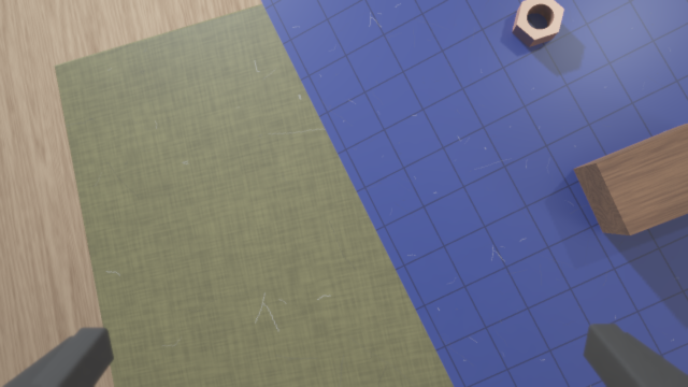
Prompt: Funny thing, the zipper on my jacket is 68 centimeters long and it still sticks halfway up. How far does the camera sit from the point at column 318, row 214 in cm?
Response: About 31 centimeters.

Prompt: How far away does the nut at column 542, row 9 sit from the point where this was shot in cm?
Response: About 29 centimeters.

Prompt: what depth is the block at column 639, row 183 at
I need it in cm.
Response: About 25 centimeters.

